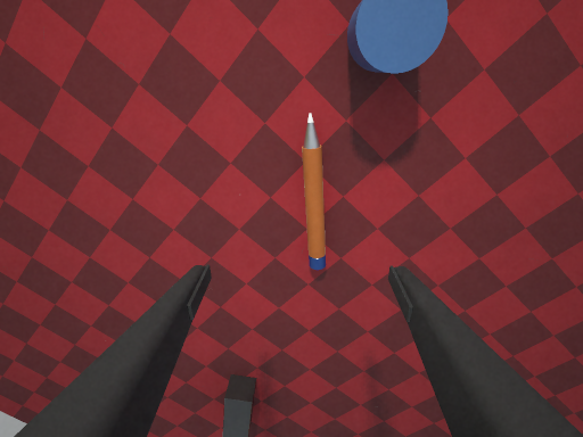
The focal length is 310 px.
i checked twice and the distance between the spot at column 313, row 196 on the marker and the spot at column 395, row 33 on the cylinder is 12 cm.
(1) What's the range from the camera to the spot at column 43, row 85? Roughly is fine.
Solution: 23 cm.
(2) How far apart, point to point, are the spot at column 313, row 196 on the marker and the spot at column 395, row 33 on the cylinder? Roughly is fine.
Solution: 12 cm.
